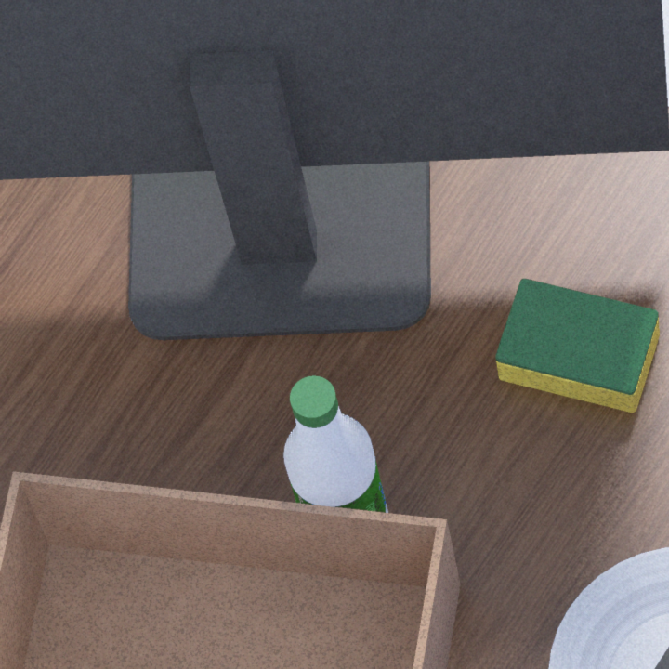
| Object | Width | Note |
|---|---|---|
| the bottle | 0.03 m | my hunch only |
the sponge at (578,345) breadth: 0.07 m
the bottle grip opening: 0.06 m
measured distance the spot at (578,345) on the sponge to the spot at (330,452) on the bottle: 0.25 m
